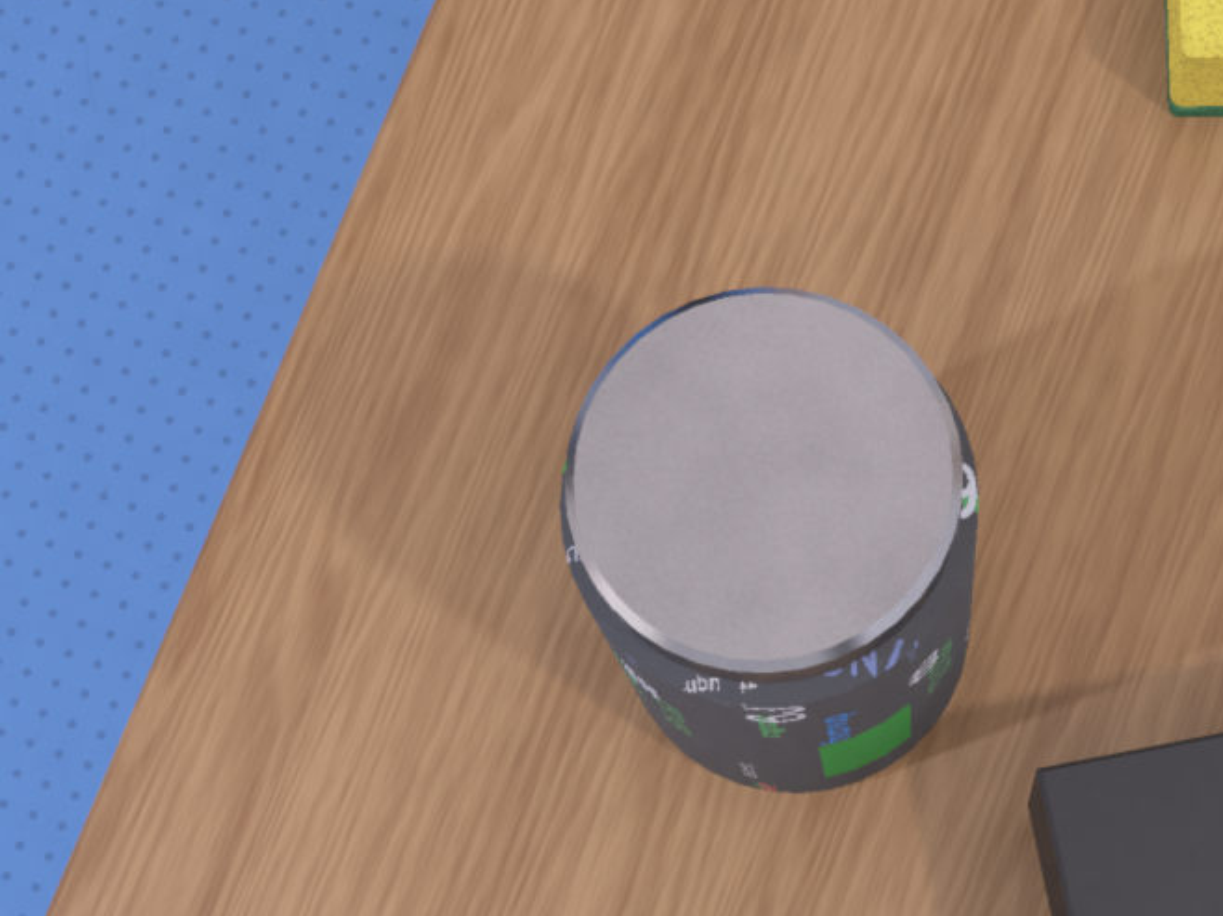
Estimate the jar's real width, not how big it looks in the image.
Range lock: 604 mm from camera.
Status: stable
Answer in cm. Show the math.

Distance: about 60.4 cm, as given
Edge pixels: (562, 524), (975, 554)
Apparent size = sqrt((975 - 562)^2 + (554 - 524)^2) = 414 px
Focal length: about 2720 px
Actual size = distance * apparent size / focal length = 60.4 * 414 / 2720 = 9.2 cm
